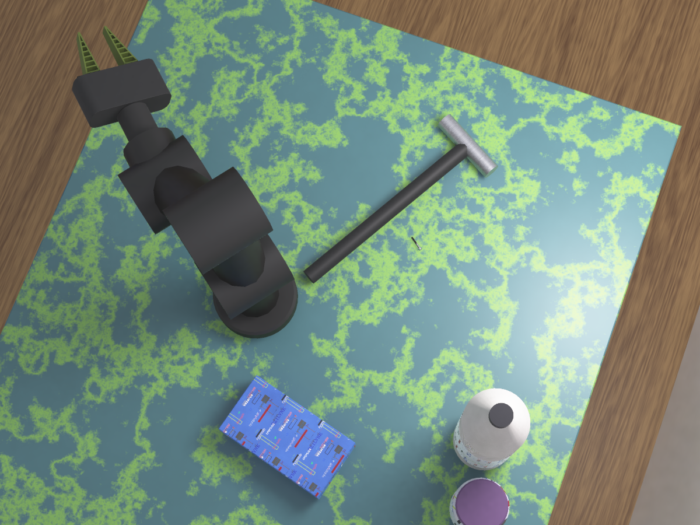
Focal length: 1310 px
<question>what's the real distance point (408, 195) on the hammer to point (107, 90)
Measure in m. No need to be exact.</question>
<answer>0.5 m</answer>
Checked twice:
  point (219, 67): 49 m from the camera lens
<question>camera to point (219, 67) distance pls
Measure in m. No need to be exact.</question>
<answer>I think there's been a mix-up: it looks like 2.1 m, not 49 m.</answer>
